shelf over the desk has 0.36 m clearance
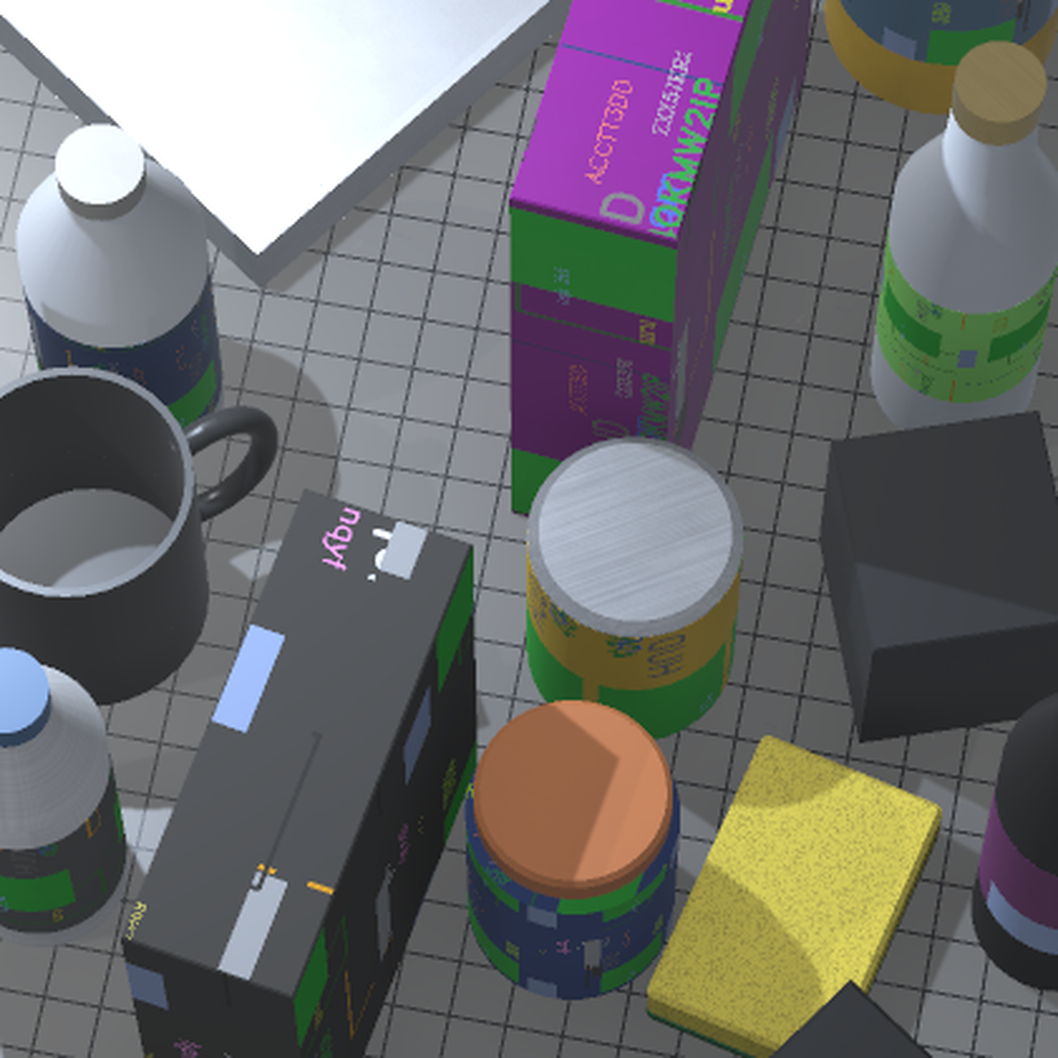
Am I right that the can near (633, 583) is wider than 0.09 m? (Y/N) N.
